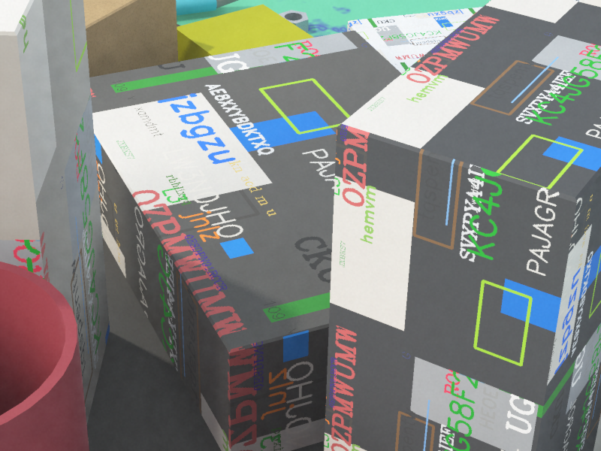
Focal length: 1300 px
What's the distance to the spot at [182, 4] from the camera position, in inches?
29.7

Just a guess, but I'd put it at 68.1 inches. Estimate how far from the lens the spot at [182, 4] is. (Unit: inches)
29.7

